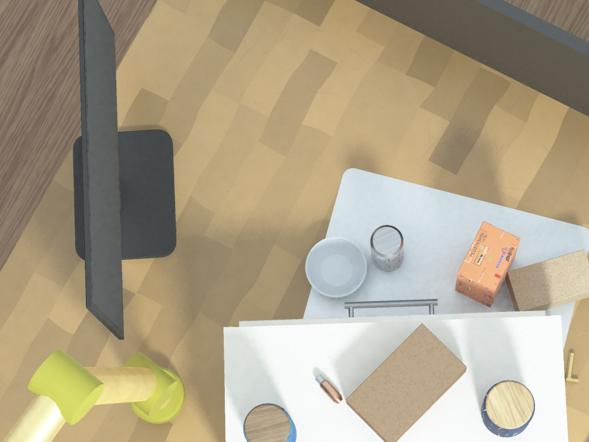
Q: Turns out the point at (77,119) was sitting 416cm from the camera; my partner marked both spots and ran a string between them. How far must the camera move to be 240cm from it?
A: 176cm.
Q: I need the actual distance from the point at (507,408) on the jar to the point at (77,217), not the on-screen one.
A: Approximately 83cm.
